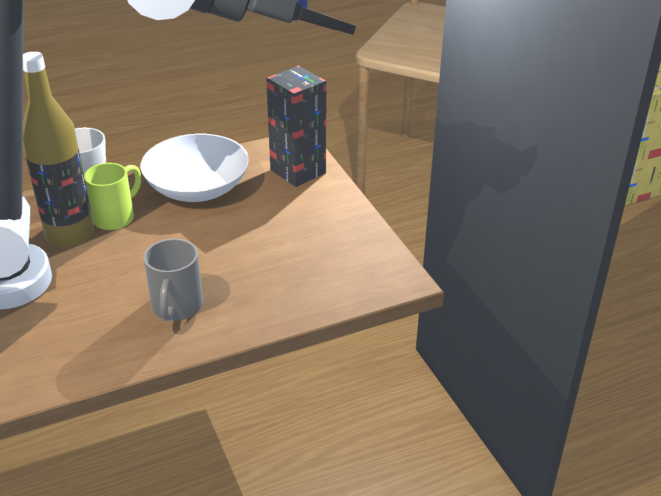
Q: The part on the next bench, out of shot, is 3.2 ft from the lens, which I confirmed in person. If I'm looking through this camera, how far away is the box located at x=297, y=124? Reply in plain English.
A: The box located at x=297, y=124 sits 4.8 ft from the camera.
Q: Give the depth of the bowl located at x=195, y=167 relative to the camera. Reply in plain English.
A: In camera coordinates, the bowl located at x=195, y=167 has a depth of 5.1 ft.
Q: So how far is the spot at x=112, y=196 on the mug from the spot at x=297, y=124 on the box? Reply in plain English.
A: A string stretched from the spot at x=112, y=196 on the mug to the spot at x=297, y=124 on the box would measure 1 ft.
